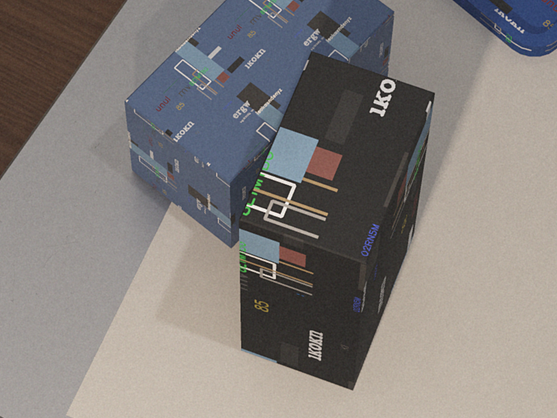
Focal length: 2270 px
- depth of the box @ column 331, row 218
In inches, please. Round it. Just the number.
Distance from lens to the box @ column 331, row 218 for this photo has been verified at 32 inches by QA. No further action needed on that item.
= 32
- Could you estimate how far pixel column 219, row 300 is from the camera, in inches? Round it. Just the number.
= 37
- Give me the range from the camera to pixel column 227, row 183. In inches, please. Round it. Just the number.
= 35
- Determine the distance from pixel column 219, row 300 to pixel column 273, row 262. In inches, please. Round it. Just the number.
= 4
